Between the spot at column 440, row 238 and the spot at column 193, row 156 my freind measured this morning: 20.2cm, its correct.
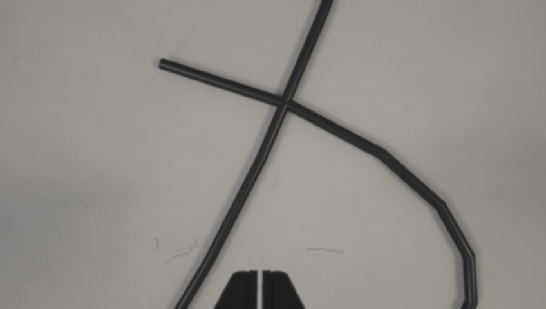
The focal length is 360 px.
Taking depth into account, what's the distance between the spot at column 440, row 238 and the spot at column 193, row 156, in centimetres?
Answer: 20.2cm.
